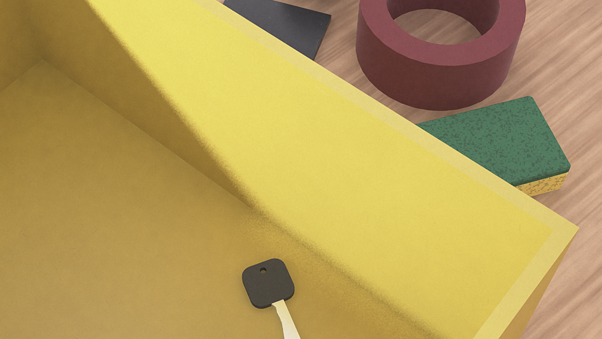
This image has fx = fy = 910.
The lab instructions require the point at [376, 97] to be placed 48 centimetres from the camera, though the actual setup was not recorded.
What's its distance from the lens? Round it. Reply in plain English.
The depth of the point at [376, 97] is 62 centimetres.

